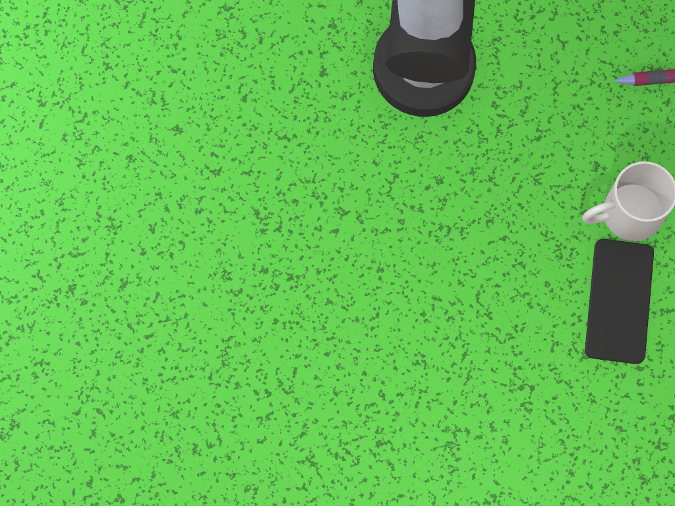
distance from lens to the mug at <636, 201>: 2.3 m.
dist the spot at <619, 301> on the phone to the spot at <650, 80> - 0.3 m.
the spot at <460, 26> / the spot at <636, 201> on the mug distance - 0.3 m.
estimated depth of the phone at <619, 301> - 2.3 m.
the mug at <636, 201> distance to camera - 2.3 m.
